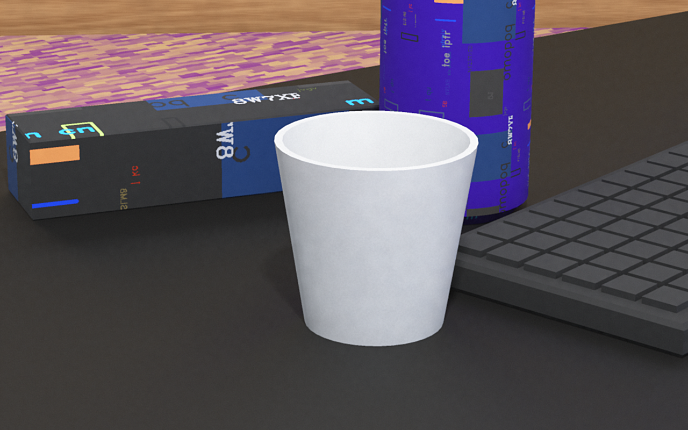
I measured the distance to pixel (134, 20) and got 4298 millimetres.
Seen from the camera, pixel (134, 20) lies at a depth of 4298 millimetres.
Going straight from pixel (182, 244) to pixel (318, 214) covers 162 millimetres.
